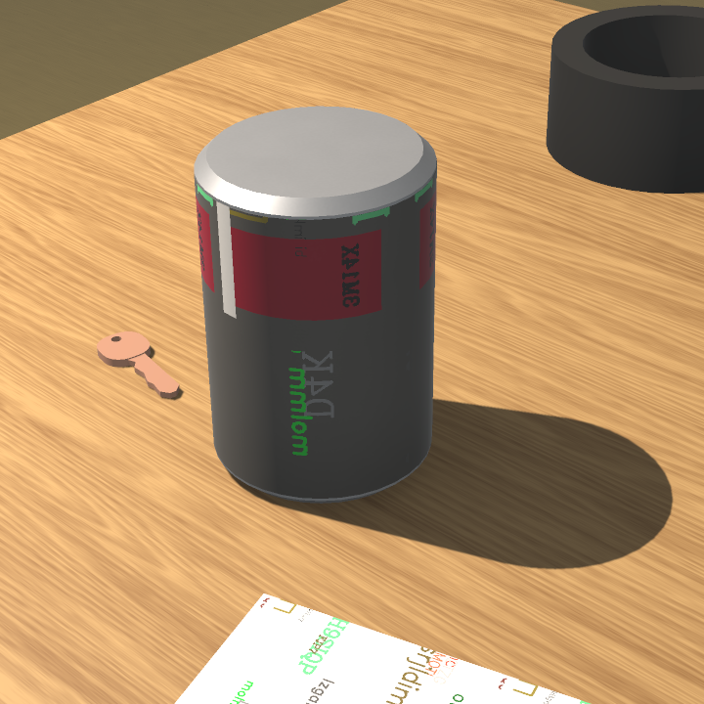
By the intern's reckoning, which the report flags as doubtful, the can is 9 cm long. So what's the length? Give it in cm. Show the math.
Depth: about 49.2 cm
Edge pixels: (315, 107), (315, 503)
Size in pixels = 503 - 107 = 396 px
Focal length: about 1540 px
Actual size = depth * size in pixels / focal length = 49.2 * 396 / 1540 = 12.7 cm
